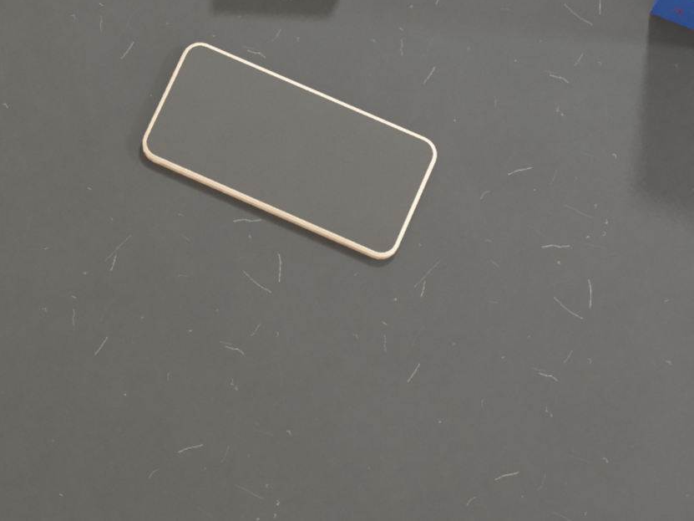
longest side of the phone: 0.16 m
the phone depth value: 1.32 m
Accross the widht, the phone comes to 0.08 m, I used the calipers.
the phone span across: 0.08 m
